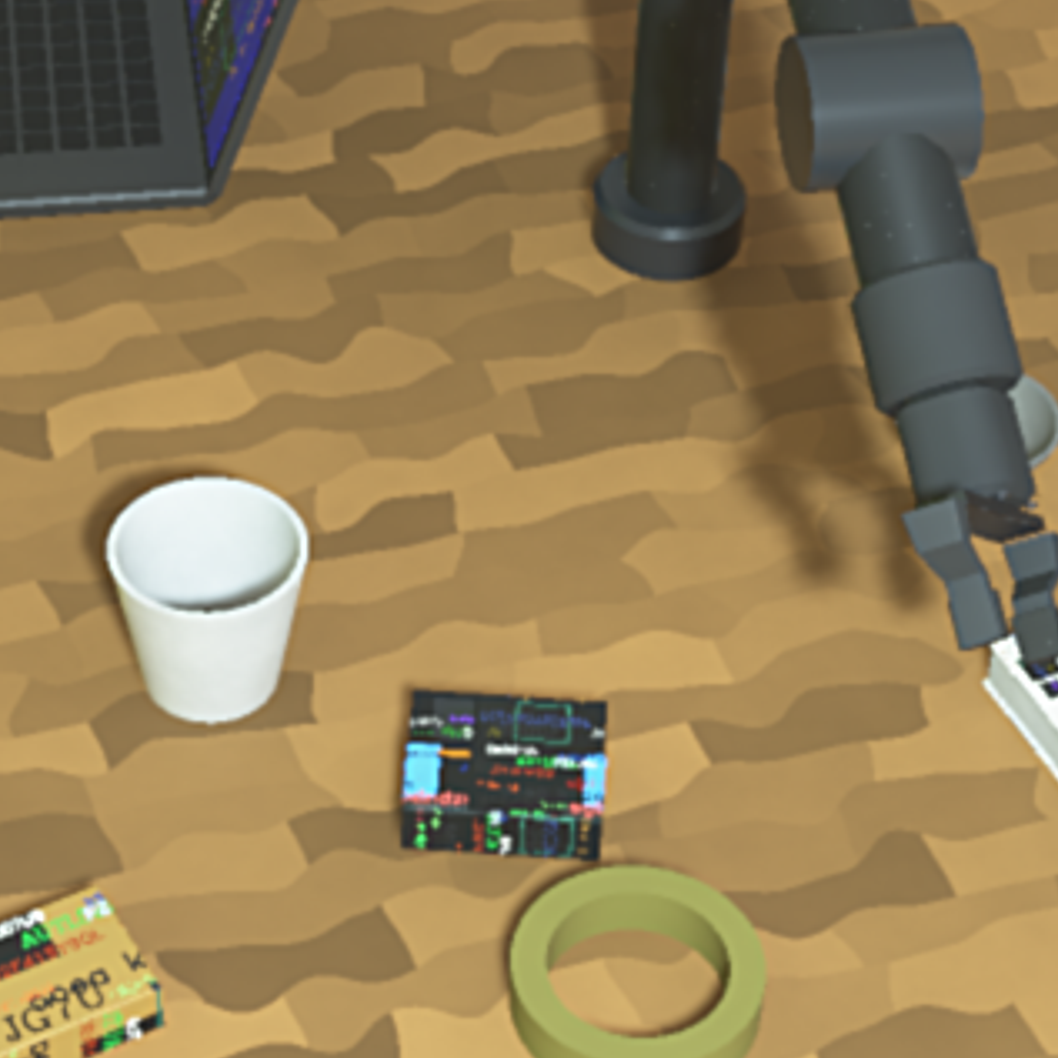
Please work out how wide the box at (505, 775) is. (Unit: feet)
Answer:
0.3 feet.
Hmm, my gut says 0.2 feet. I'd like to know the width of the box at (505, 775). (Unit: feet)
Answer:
0.3 feet.
